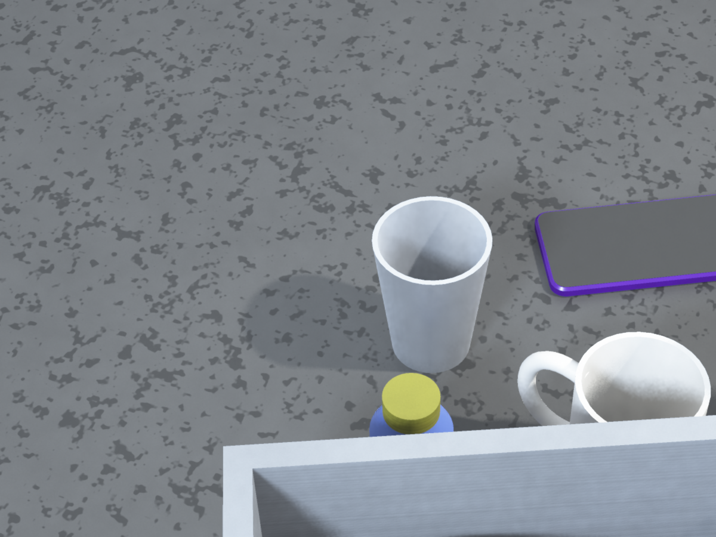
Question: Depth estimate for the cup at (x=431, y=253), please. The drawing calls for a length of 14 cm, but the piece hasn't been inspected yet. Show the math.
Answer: Actual span ~ 10.5 cm
Endpoints: (423, 197), (456, 365)
Span in the image = sqrt((456 - 423)**2 + (365 - 197)**2) = 171 px
Focal length ~ 1530 px
Distance = focal length * actual span / span in the image = 1530 * 10.5 / 171 = 93.9 cm
